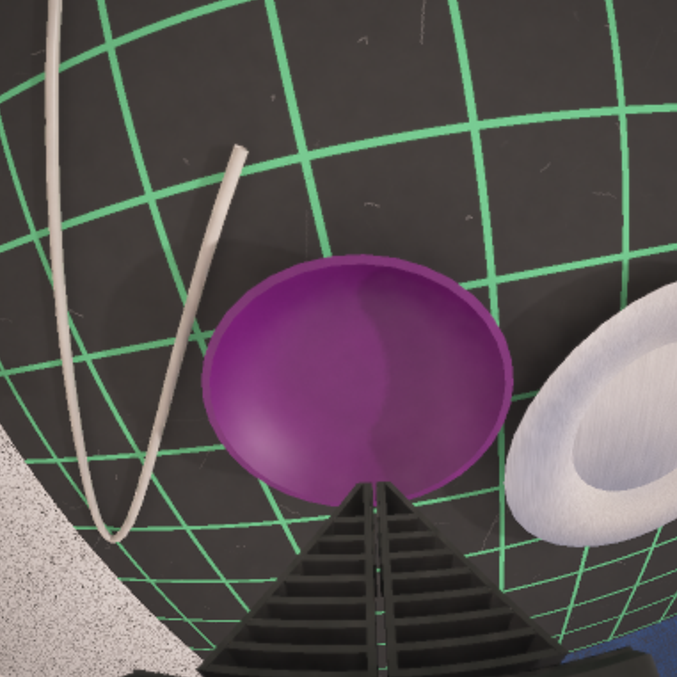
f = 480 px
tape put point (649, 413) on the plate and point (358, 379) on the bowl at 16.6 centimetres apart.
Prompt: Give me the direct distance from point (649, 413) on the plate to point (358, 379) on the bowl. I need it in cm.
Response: 16.6 centimetres

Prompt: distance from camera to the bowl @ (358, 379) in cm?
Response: 21.3 centimetres

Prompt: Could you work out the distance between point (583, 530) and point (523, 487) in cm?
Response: 7.5 centimetres

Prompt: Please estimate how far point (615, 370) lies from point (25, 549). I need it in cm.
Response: 272 centimetres

